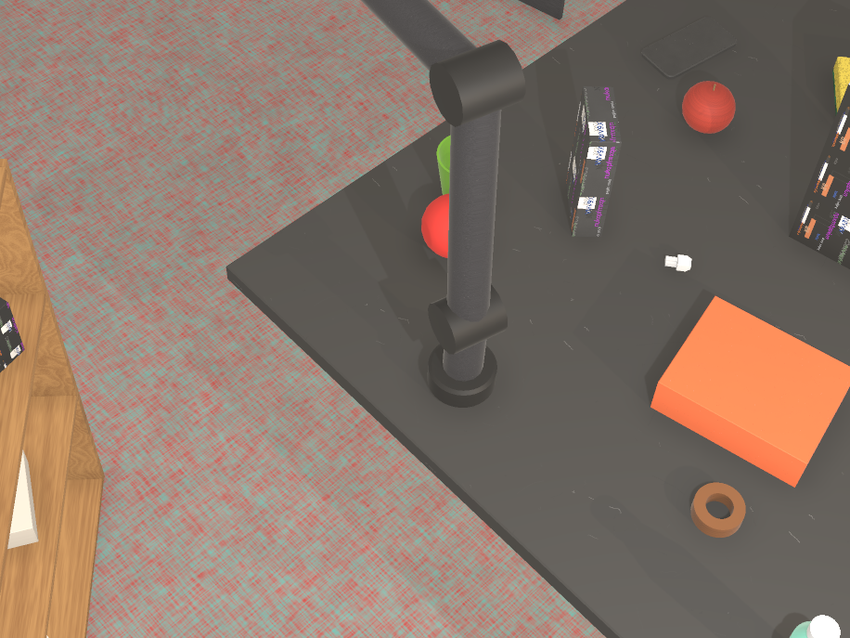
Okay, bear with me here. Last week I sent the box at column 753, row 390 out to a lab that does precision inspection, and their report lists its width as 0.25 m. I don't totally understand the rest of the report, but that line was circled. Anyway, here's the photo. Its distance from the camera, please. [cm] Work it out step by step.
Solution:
True size = 25.0 cm (given)
Edge pixels: (680, 349), (826, 429)
Apparent size = sqrt((826 - 680)**2 + (429 - 349)**2) = 166 px
Focal length ~ 1360 px
Depth = focal length * true size / apparent size = 1360 * 25.0 / 166 = 204.8 cm
